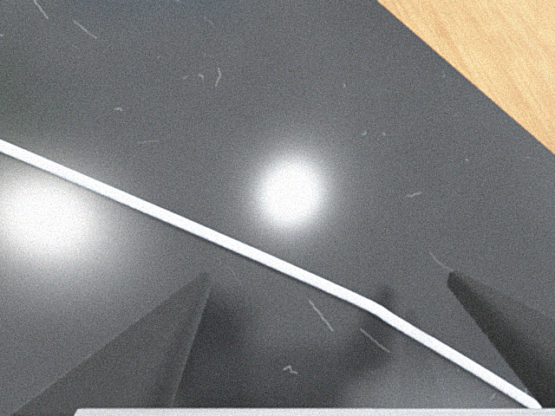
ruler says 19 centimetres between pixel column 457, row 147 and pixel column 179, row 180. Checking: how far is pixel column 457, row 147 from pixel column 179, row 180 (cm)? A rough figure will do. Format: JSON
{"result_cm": 19}
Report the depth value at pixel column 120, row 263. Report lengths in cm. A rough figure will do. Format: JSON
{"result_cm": 15}
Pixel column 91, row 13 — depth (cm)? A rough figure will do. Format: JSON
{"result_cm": 20}
